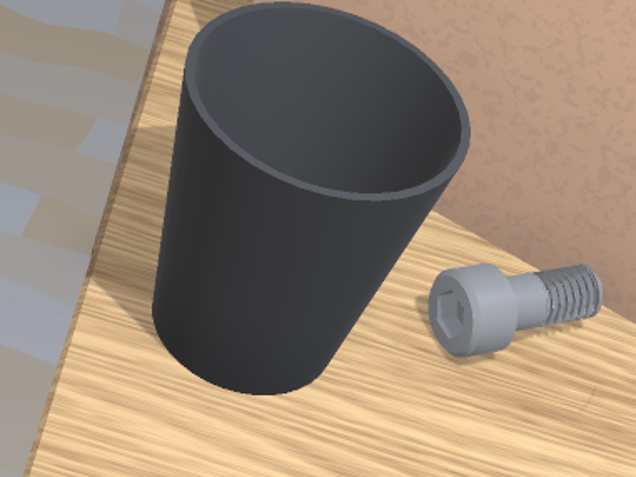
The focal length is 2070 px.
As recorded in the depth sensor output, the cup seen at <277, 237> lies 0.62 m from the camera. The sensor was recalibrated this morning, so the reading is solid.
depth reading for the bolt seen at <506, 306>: 0.707 m
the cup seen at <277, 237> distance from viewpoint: 0.62 m
